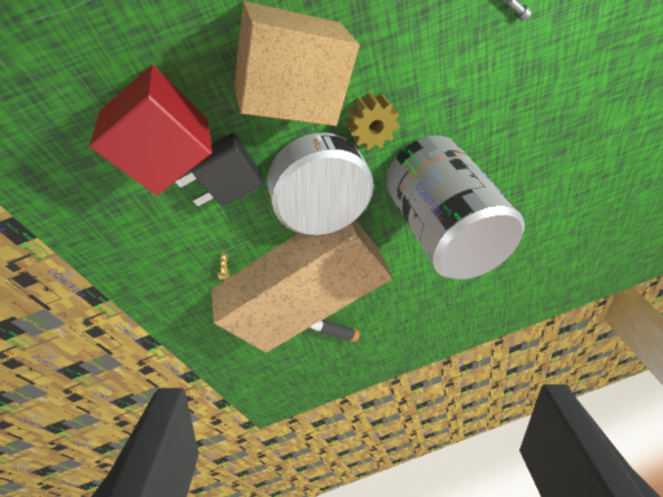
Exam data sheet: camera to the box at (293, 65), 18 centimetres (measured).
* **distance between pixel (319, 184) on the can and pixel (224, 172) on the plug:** 5.2 centimetres
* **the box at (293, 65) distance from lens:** 18 centimetres
